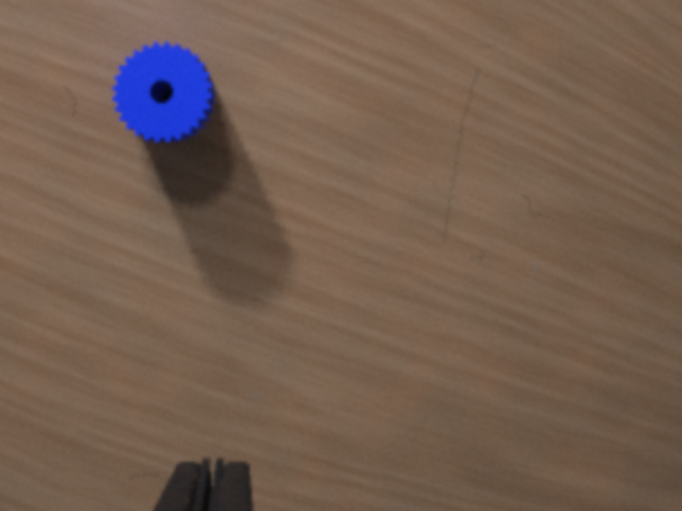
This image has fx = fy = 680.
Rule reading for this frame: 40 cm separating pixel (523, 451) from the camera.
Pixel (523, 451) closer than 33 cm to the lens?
No.
